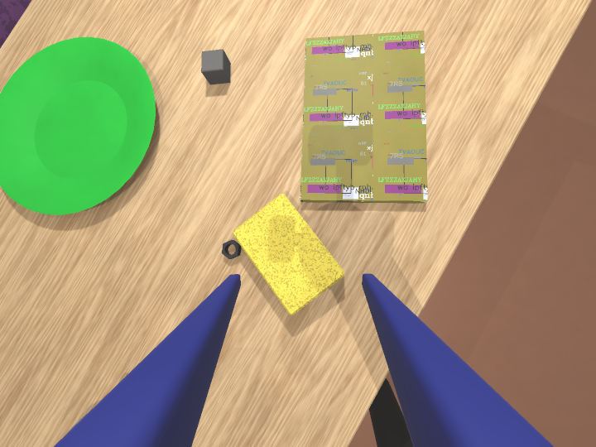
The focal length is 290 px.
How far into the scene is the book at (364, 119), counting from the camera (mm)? 328
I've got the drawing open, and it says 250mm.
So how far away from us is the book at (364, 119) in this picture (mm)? 250
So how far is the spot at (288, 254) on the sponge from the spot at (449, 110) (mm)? 188
